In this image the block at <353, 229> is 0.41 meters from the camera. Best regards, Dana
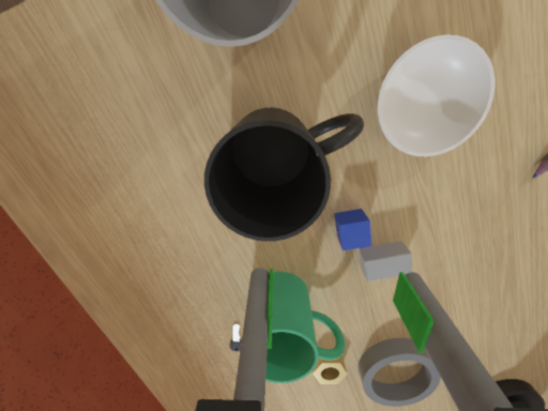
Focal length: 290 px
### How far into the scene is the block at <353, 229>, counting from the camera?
0.41 meters.

